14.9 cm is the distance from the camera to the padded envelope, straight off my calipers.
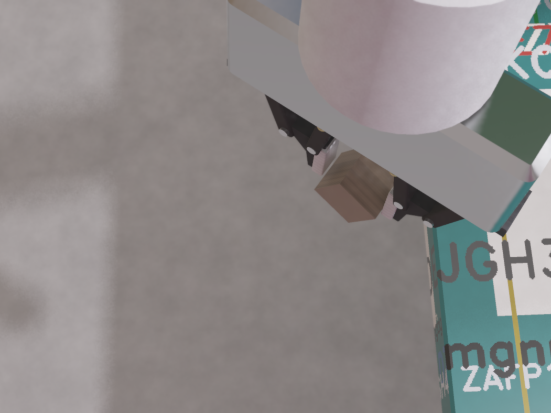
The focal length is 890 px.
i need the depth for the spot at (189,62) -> 149.3 cm.
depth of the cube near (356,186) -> 39.3 cm.
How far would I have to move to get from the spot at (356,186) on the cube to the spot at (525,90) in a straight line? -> 11 cm.
